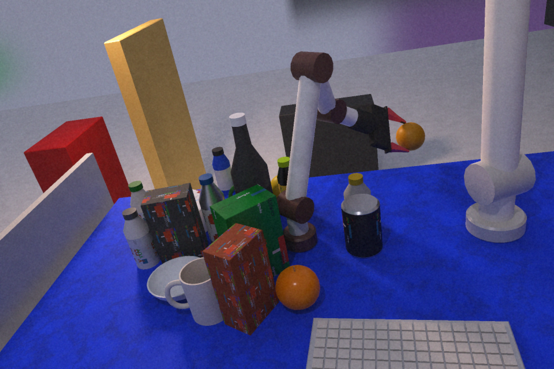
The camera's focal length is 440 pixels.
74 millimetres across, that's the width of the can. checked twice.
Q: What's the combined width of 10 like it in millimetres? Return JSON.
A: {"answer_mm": 740}
